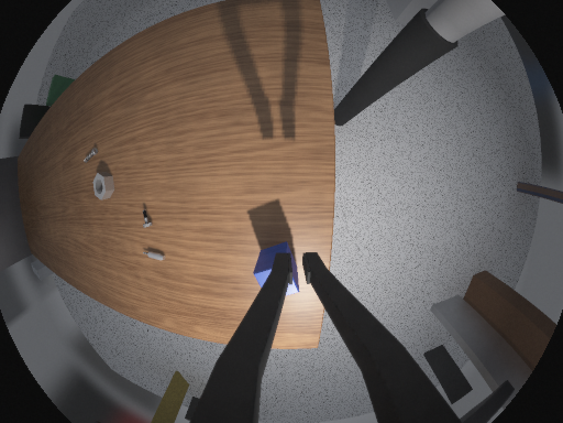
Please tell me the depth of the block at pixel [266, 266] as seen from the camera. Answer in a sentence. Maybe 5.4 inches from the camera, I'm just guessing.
The depth at the block at pixel [266, 266] is 6.8 inches.
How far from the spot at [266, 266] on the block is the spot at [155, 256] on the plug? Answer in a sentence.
From the spot at [155, 256] on the plug to the spot at [266, 266] on the block it is 6.9 inches.
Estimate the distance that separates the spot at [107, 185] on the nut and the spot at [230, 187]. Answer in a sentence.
A string stretched from the spot at [107, 185] on the nut to the spot at [230, 187] would measure 8.2 inches.
